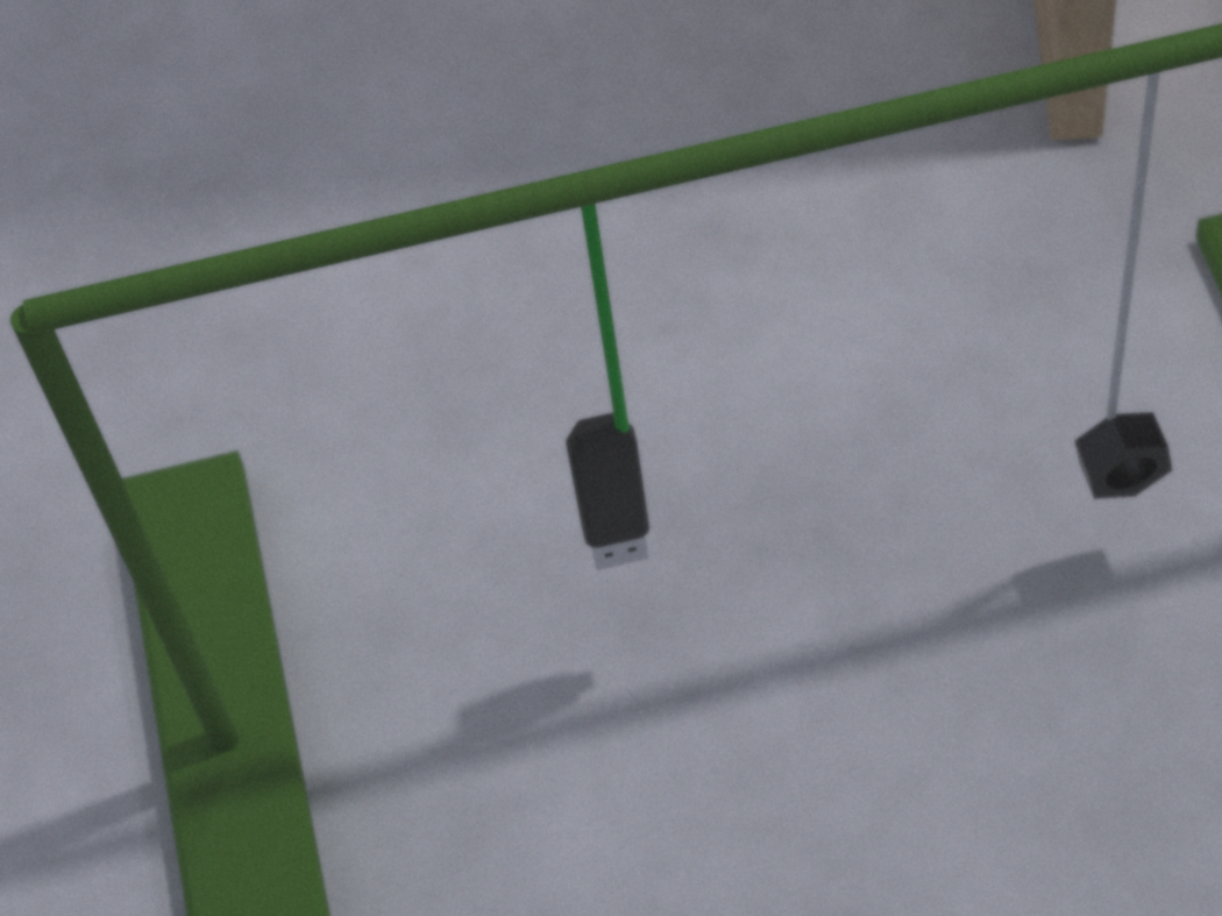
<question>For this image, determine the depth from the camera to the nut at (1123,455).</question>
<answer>Roughly 58.8 cm from the viewpoint.</answer>
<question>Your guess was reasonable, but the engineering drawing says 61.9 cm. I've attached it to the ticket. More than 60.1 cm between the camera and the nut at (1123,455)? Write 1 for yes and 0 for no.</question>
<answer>1</answer>
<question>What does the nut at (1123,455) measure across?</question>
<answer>2.1 cm wide.</answer>
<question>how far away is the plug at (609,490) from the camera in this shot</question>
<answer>Depth: 58.4 cm.</answer>
